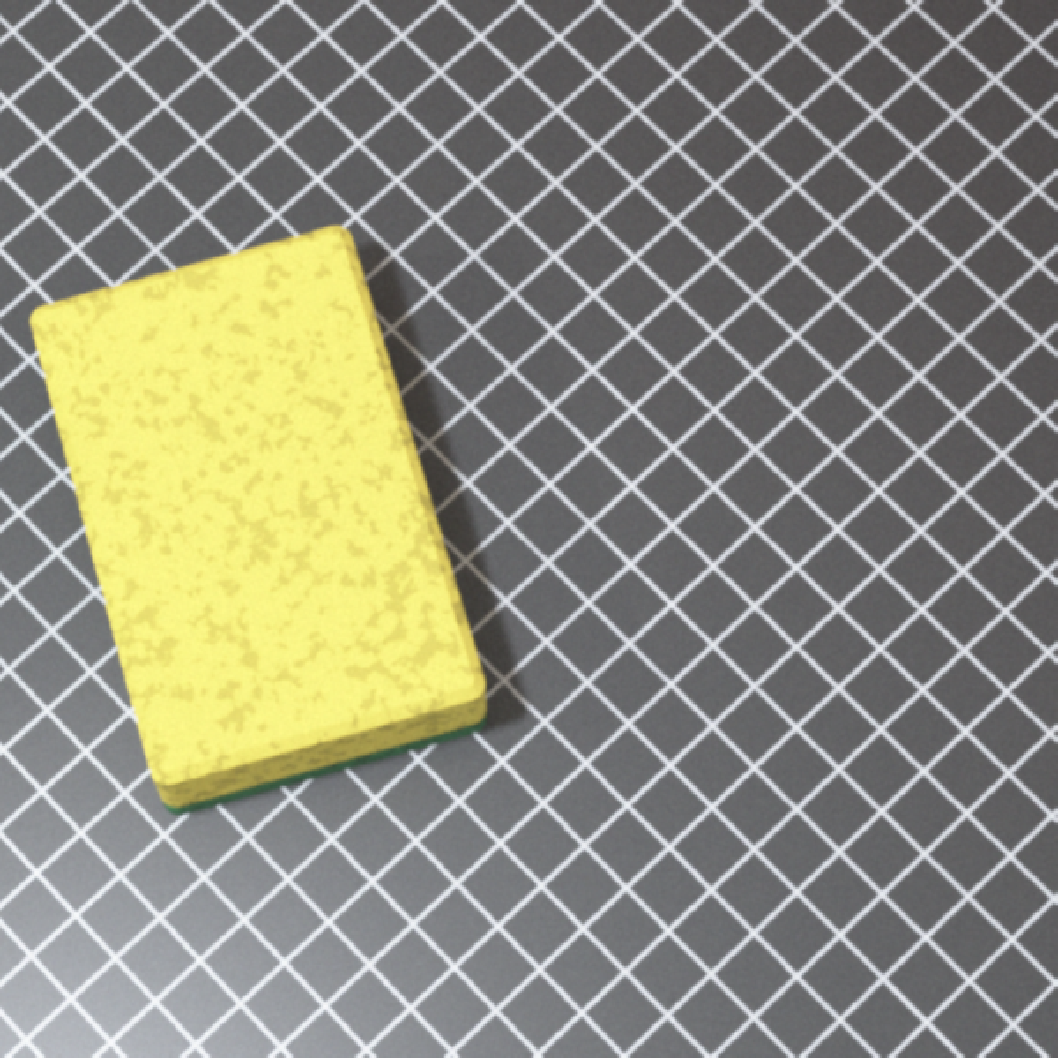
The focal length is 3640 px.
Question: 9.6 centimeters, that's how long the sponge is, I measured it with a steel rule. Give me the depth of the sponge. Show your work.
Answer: True size ≈ 9.6 cm, as given
Opposite edges: (188, 266), (330, 772)
Apparent size = sqrt((330 - 188)^2 + (772 - 266)^2) = 526 px
Distance from the camera = focal length * true size / apparent size = 3640 * 9.6 / 526 = 66.4 cm
